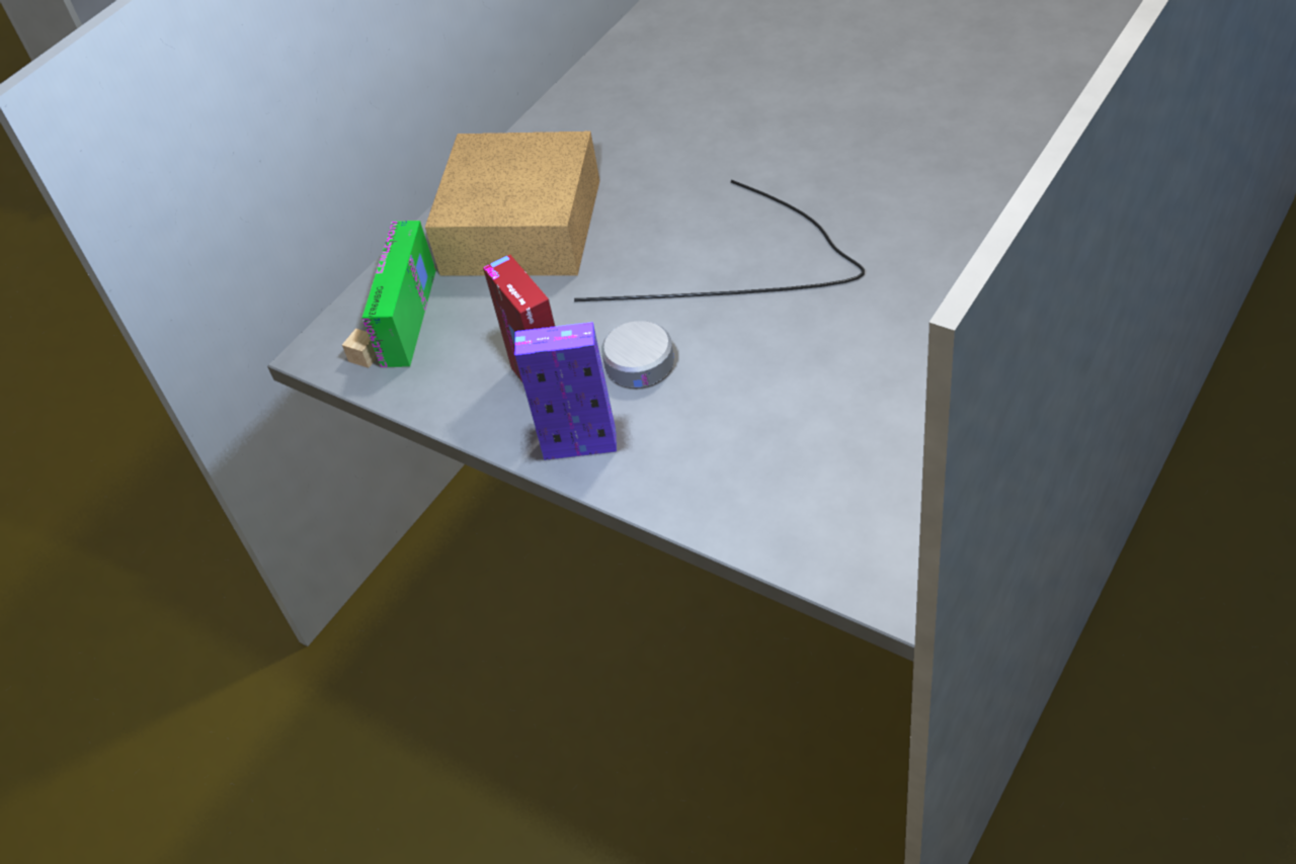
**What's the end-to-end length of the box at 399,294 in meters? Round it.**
Around 0.2 m

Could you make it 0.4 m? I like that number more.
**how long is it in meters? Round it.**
Around 0.2 m

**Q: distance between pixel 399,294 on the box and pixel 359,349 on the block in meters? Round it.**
Around 0.1 m

